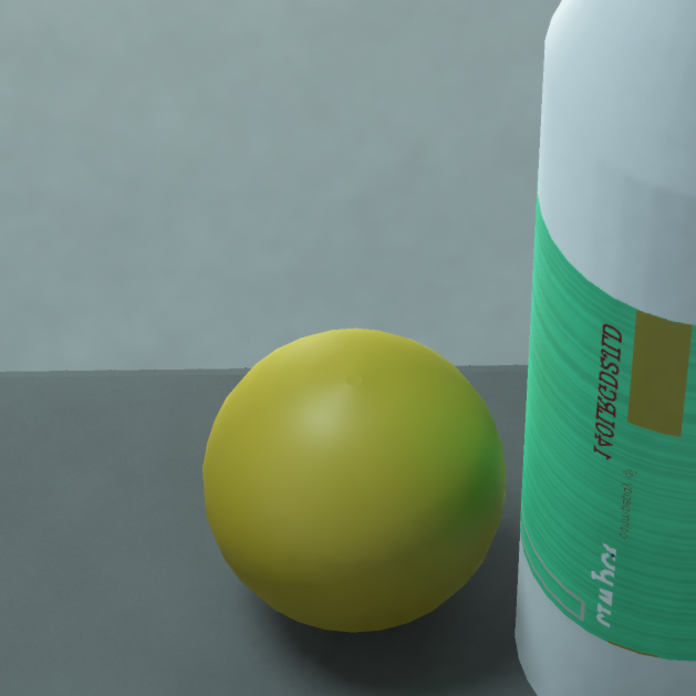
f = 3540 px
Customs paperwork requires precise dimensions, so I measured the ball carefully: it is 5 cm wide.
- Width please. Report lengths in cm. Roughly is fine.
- The span of the ball from edge to edge is 5 cm.
